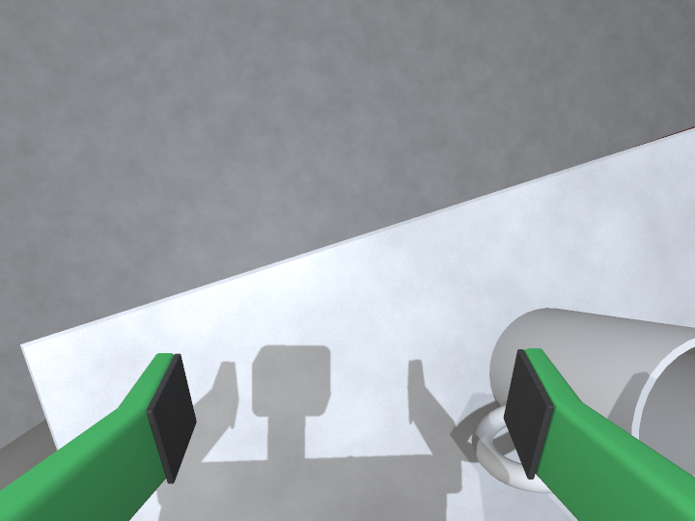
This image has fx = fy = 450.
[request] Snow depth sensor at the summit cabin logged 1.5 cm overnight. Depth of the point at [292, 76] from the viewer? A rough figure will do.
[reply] 113 cm
